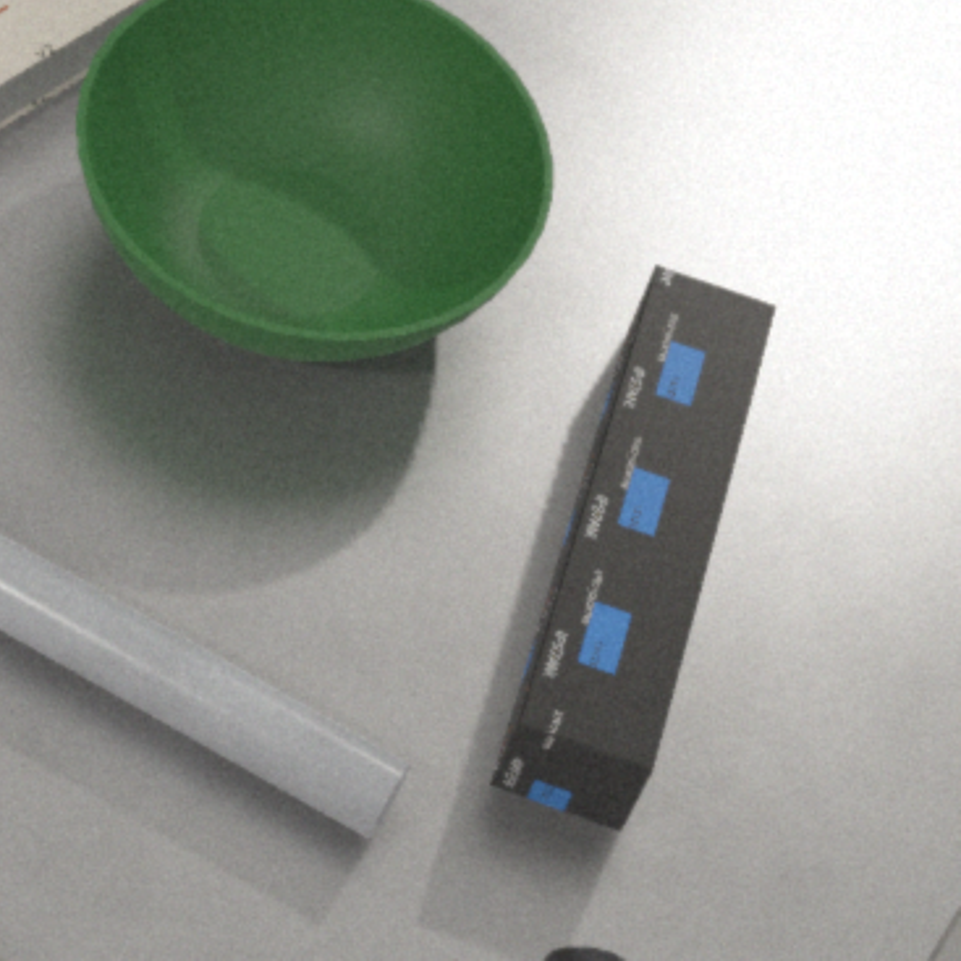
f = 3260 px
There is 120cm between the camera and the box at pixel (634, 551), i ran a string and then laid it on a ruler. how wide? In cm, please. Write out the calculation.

Depth ≈ 120.0 cm (given)
Endpoints: (570, 527), (705, 567)
Size in the image = √((705 - 570)² + (567 - 527)²) = 141 px
Physical size = depth · size in the image / focal length = 120.0 · 141 / 3260 = 5.2 cm
